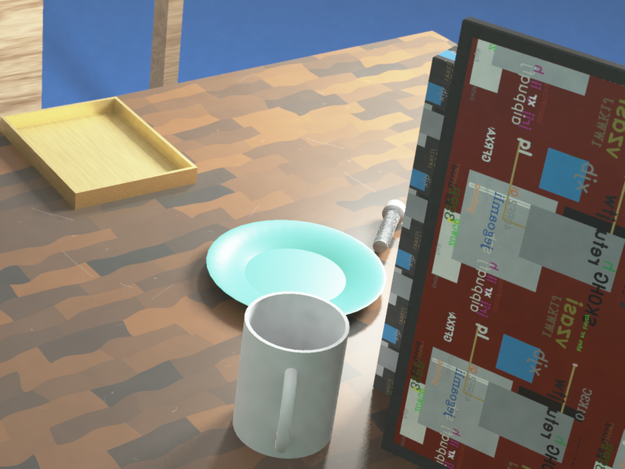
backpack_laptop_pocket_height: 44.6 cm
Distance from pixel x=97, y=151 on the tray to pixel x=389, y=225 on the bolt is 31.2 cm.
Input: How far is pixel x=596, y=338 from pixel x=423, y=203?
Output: approximately 23 cm
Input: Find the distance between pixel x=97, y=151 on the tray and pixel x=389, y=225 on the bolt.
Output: 31.2 cm
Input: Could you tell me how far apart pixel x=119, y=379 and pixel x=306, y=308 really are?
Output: approximately 16.1 cm
